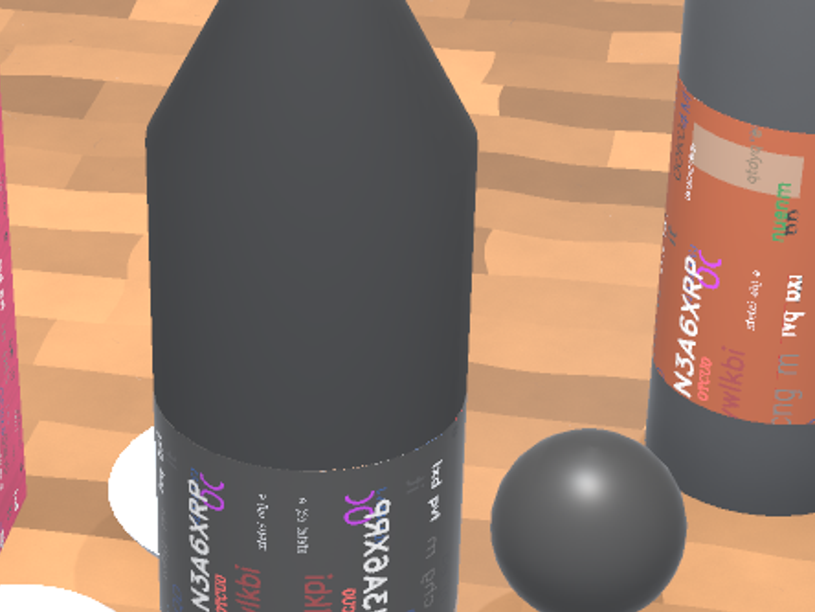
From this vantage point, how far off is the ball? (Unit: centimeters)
85.7 cm
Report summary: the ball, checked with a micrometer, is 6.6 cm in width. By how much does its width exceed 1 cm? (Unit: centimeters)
5.6 cm
